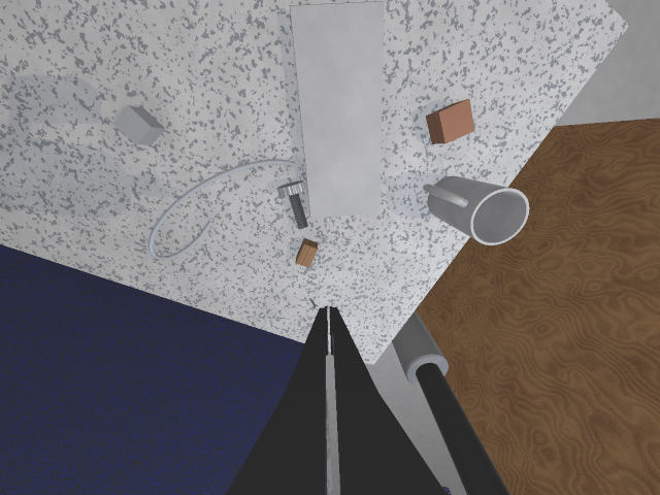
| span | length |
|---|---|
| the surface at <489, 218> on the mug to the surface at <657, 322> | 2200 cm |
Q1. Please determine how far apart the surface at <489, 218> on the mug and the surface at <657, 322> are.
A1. 2200 cm can't be right. It looks like about 28.2 cm.

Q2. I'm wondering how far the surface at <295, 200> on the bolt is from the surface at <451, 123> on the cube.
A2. 21.9 cm.

